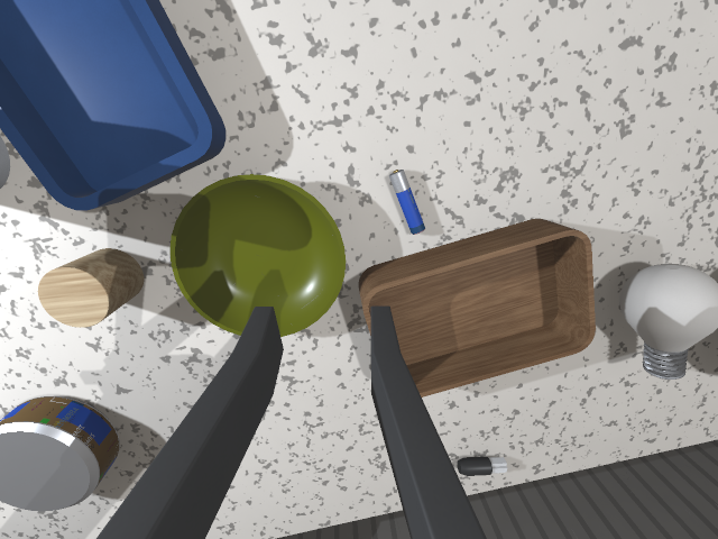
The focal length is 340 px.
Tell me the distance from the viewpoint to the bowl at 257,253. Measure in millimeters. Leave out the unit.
240

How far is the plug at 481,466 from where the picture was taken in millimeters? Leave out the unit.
312

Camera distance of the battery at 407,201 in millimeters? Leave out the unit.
230

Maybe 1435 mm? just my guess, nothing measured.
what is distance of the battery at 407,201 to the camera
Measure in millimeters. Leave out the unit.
230

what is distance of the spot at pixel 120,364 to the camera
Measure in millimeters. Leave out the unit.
265

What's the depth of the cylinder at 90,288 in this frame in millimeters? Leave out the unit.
202

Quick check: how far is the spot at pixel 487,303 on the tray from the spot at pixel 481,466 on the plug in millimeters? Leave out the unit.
159

